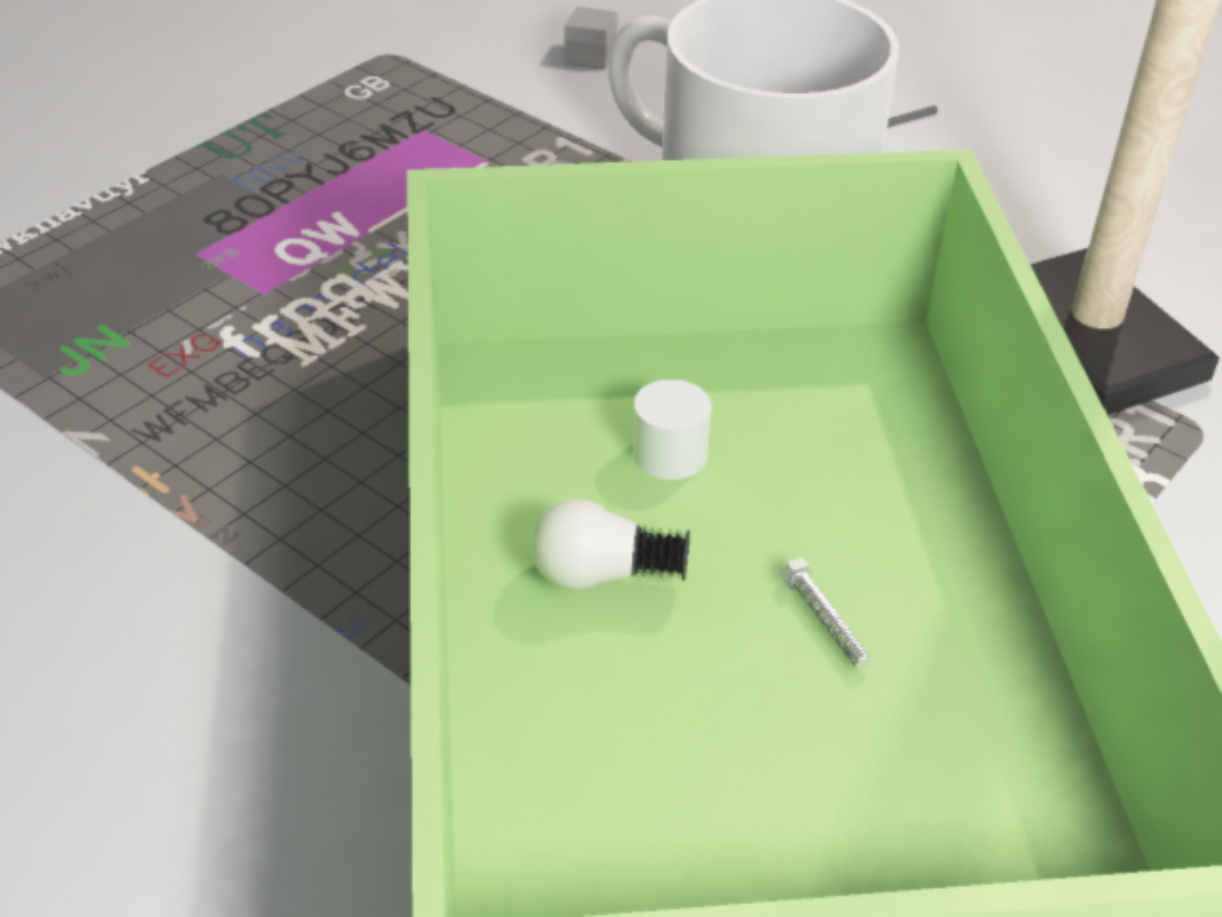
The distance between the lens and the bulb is 0.47 m.
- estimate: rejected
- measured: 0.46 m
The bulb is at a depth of 0.46 m.
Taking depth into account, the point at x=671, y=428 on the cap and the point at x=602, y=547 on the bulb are 0.06 m apart.
